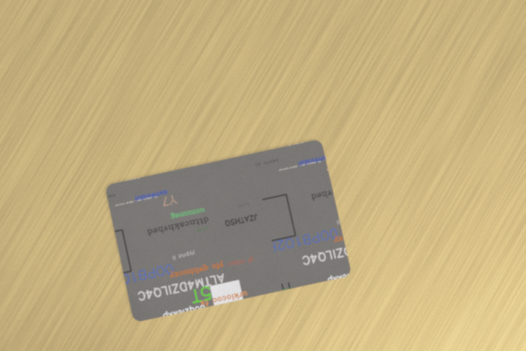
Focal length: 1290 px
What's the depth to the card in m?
0.5 metres
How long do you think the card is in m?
0.086 metres
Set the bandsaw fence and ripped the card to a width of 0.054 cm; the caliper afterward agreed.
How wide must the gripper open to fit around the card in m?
I think there's been a mix-up: it looks like 0.054 metres, not 0.054 cm.
